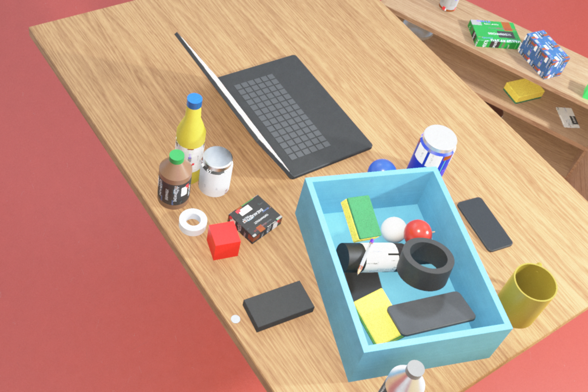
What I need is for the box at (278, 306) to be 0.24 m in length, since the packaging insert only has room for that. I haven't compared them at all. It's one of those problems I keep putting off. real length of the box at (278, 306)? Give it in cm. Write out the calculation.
Depth: about 148.1 cm
Edges: (248, 316), (307, 295)
Size in pixels = sqrt((307 - 248)^2 + (316 - 295)^2) = 63 px
Focal length: about 760 px
Actual size = depth * size in pixels / focal length = 148.1 * 63 / 760 = 12.3 cm
